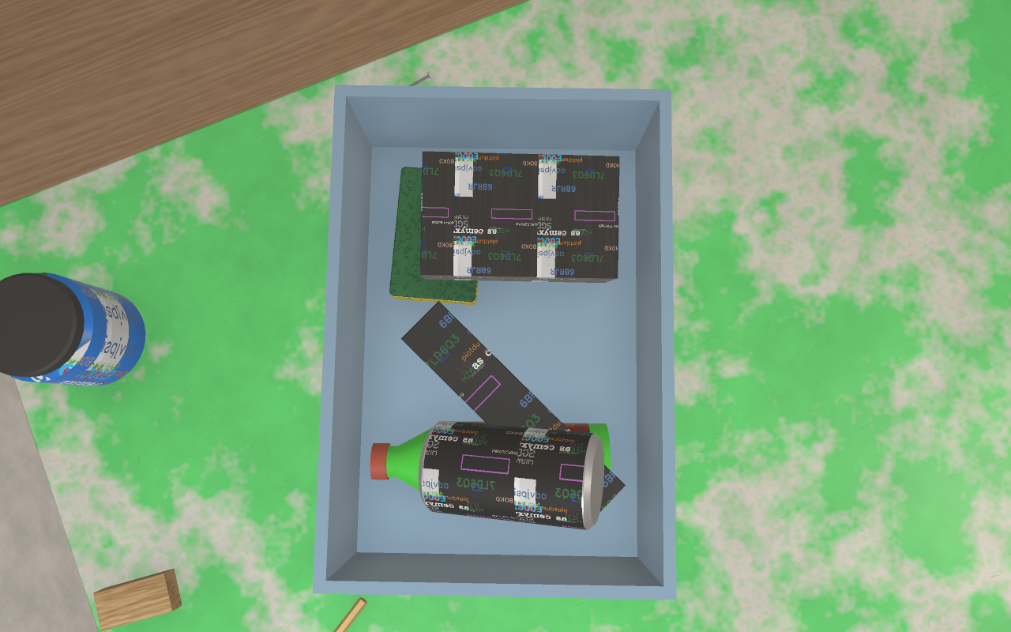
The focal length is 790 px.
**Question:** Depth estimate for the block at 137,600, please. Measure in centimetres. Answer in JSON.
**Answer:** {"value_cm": 66.2}

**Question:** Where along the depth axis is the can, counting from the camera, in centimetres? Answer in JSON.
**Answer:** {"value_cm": 53.4}

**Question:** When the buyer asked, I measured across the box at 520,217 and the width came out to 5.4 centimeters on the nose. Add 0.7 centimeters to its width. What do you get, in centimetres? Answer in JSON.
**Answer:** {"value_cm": 6.1}

